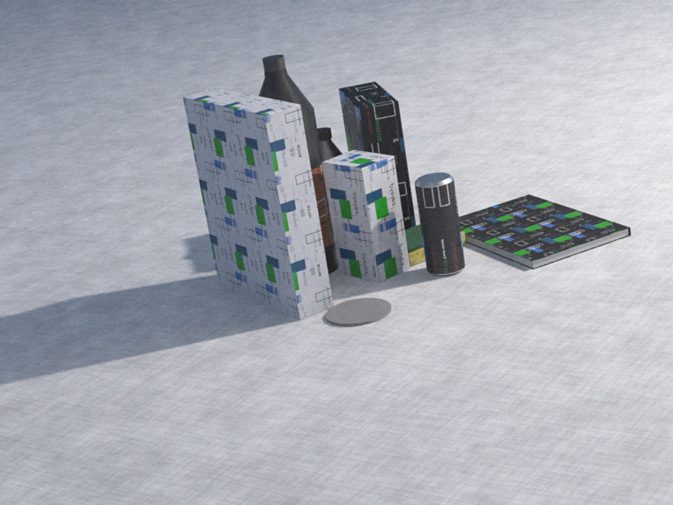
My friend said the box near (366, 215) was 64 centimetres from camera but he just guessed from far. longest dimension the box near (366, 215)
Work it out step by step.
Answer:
Depth ~ 197.7 cm
Endpoints: (356, 151), (376, 282)
Apparent size = sqrt((376 - 356)**2 + (282 - 151)**2) = 133 px
Focal length ~ 1440 px
True size = depth * apparent size / focal length = 197.7 * 133 / 1440 = 18.3 cm
